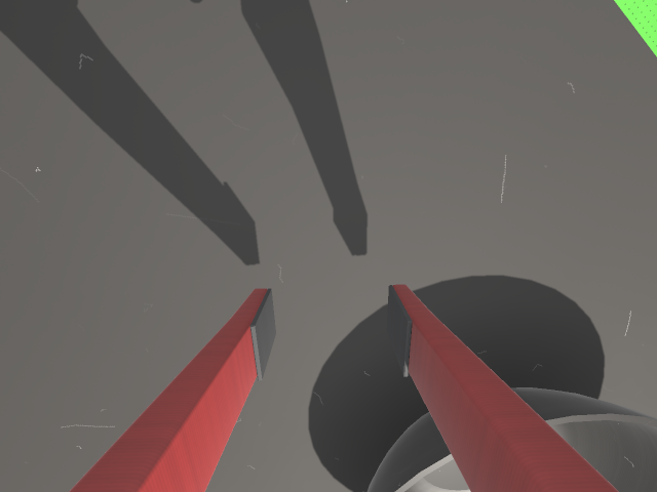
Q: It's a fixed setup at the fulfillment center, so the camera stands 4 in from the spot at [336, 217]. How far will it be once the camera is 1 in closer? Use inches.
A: Going by the figure you gave, it's 3 in.
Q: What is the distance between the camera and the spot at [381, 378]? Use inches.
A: 5 in.
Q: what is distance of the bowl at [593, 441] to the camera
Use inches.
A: 5 in.
